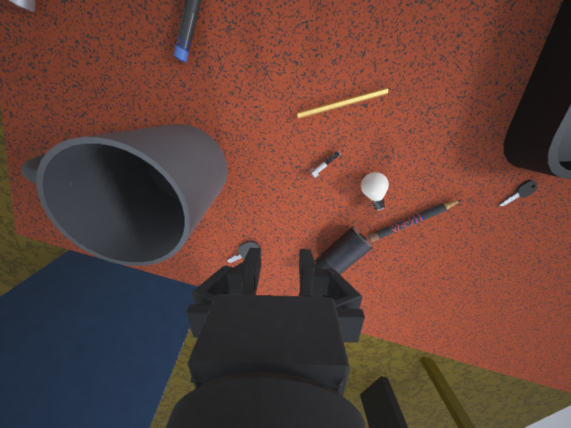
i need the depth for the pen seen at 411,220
It's 24.3 centimeters away.
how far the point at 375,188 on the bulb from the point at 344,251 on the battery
Roughly 7.6 centimeters.
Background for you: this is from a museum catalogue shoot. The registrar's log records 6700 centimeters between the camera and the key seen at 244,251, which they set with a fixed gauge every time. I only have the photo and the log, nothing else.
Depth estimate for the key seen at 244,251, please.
6700 centimeters can't be right. It looks like about 26.1 centimeters.
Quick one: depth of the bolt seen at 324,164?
The bolt seen at 324,164 sits about 21.2 centimeters away.
